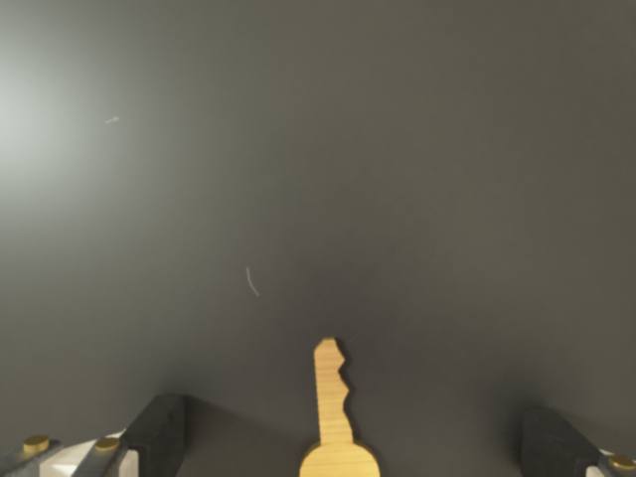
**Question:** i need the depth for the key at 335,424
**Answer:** approximately 12.3 centimeters

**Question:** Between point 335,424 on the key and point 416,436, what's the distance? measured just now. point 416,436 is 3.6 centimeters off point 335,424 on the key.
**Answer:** 3.6 centimeters

